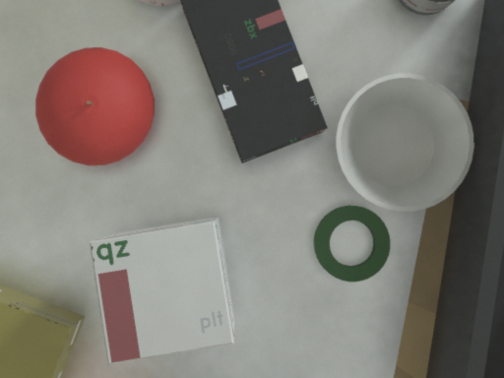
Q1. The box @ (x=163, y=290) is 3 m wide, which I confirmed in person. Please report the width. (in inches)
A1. It looks closer to 3 inches, so I'd double-check that 3 m.

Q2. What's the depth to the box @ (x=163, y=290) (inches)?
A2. ~35 inches.

